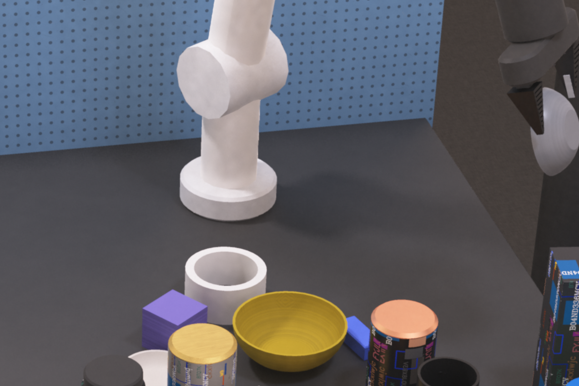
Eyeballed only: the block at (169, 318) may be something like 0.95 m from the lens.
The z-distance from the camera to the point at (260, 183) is 2.73 m.
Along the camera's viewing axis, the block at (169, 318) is 2.42 m out.
